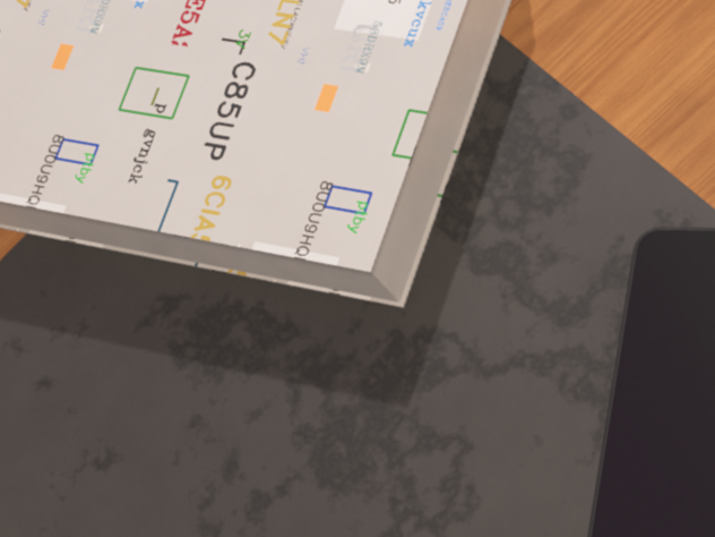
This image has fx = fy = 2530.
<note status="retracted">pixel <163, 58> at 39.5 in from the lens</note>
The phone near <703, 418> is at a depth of 36.1 in.
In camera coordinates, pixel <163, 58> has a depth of 41 in.
